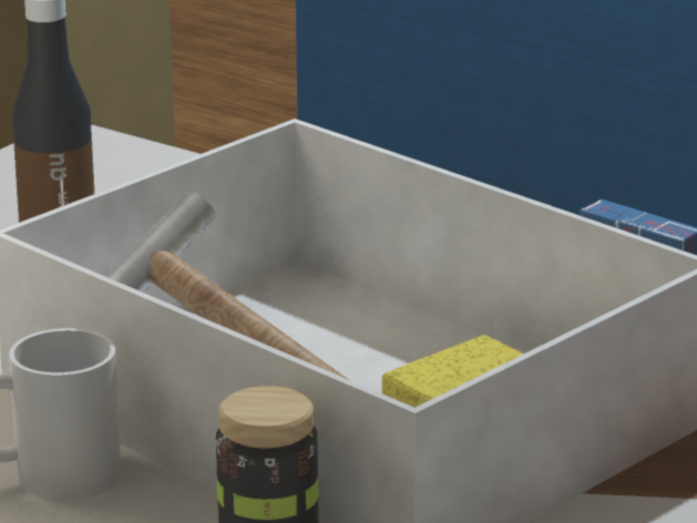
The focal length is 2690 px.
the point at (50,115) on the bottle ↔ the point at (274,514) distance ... 0.5 m
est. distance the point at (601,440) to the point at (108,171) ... 0.7 m
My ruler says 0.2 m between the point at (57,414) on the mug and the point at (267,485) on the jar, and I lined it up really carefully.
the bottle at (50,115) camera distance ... 2.2 m
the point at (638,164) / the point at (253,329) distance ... 0.9 m
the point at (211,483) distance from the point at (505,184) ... 1 m
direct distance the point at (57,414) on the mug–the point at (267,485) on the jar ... 0.2 m
